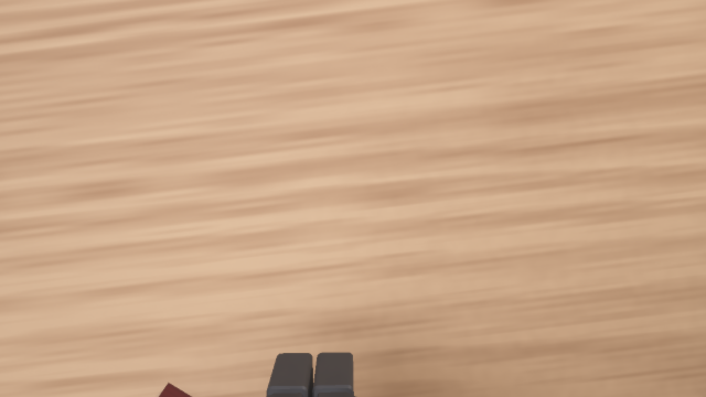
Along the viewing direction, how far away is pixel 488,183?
Approx. 20.1 cm.
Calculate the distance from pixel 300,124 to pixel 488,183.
Approx. 7.4 cm.
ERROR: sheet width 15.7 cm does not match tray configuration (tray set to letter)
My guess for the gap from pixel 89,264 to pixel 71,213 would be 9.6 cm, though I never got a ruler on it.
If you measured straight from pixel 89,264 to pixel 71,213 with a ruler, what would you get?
Approx. 2 cm.
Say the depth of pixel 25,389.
Approx. 20.9 cm.
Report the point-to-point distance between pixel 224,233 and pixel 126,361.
Approx. 6.4 cm.
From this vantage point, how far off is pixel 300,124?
Approx. 19.7 cm.
